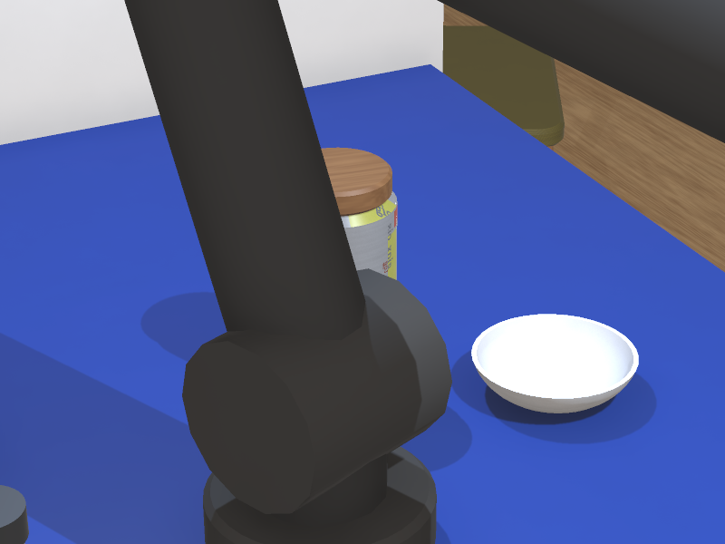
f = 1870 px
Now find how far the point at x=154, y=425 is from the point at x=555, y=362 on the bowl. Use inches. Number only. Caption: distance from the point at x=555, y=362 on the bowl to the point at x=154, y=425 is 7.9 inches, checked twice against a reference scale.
7.9
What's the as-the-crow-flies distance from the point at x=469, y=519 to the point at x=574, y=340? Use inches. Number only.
5.9
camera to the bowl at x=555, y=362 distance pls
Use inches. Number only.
36.5
